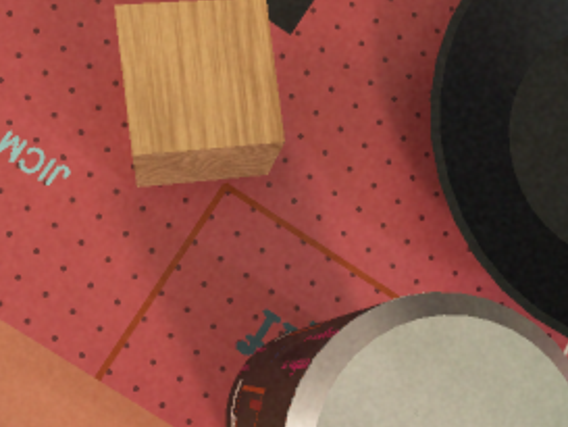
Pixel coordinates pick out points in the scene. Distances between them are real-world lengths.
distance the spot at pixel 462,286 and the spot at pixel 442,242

0.015 m

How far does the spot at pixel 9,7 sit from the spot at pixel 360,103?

0.11 m

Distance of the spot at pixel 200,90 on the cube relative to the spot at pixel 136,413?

0.096 m

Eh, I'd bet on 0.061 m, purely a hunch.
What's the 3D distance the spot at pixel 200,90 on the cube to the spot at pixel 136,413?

0.096 m

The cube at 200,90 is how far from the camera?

0.236 m

